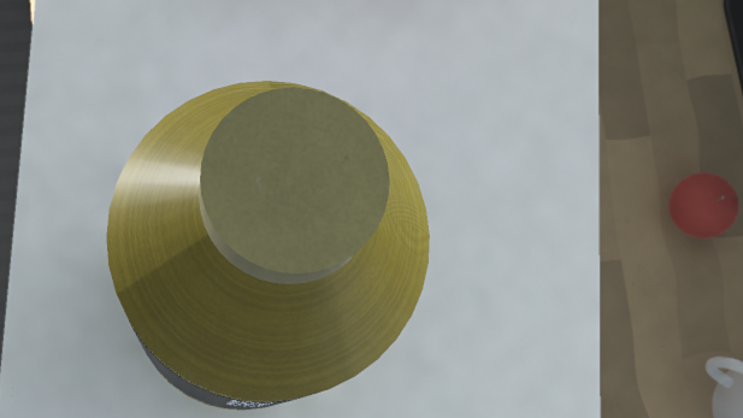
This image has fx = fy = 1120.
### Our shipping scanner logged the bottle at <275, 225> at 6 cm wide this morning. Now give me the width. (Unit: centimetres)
6

